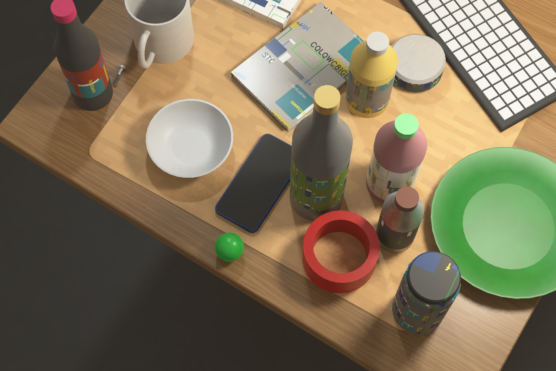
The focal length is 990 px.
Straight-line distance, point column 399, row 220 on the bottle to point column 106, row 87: 0.47 meters.
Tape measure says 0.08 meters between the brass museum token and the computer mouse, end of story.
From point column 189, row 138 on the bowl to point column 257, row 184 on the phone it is 0.12 meters.
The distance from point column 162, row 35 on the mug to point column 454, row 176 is 0.46 meters.
